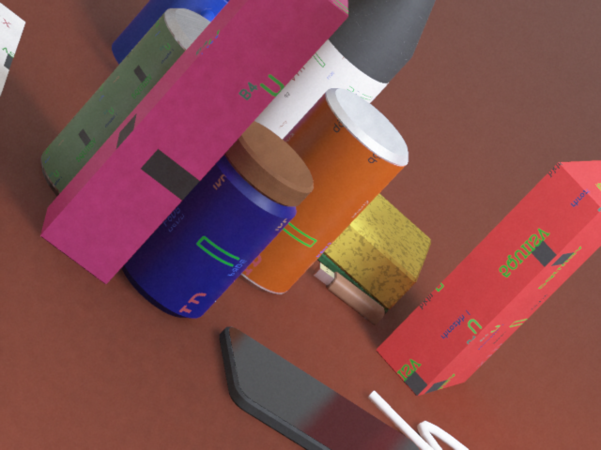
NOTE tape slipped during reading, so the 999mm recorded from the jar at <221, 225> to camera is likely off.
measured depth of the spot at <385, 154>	1367mm.
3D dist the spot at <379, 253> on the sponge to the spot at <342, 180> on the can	150mm.
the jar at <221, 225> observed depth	1255mm.
